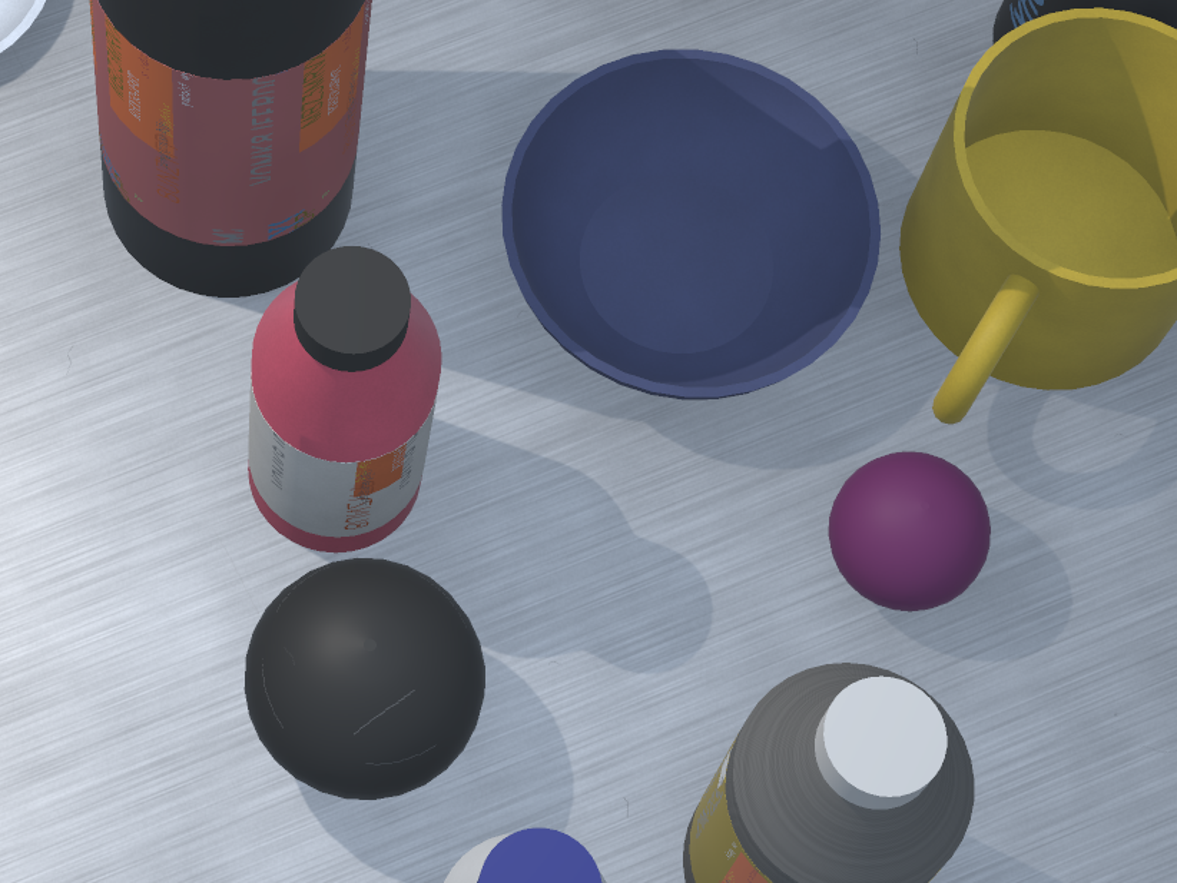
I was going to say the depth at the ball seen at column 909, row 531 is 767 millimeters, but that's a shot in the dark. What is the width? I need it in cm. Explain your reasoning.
Distance ≈ 95.3 cm
Edges: (829, 530), (990, 530)
Size in the image = 990 − 829 = 161 px
Focal length ≈ 3380 px
Actual size = distance × size in the image / focal length = 95.3 × 161 / 3380 = 4.5 cm
